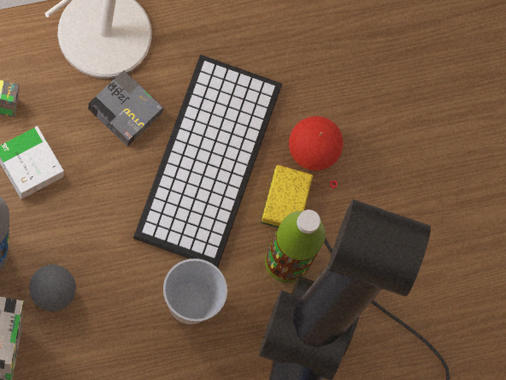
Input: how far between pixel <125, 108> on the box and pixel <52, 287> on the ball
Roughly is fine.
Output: 0.3 metres.
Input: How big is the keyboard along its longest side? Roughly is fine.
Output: 0.3 metres.
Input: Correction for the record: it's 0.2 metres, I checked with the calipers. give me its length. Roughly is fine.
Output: 0.2 metres.
